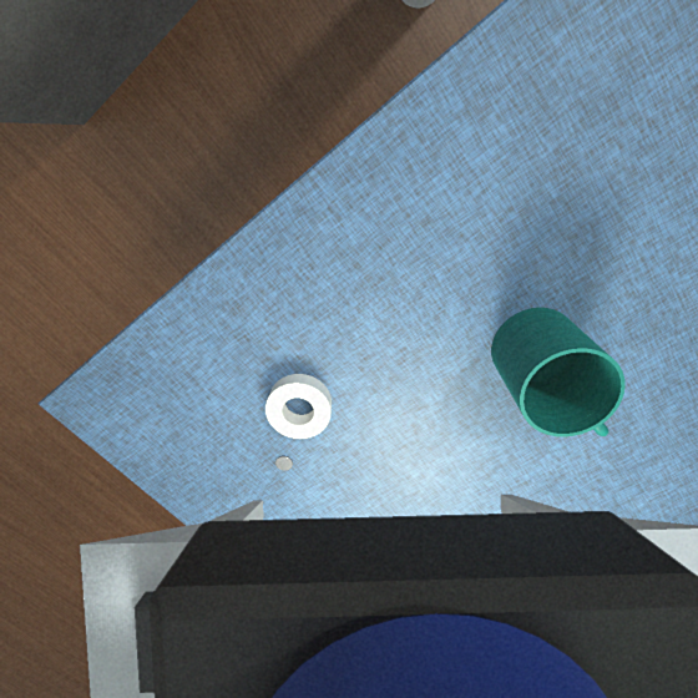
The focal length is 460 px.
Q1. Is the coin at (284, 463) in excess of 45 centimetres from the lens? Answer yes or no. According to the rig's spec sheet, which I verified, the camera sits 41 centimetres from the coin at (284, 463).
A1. No

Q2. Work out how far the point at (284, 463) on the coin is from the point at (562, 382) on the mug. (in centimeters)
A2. Straight line: 24 centimetres.

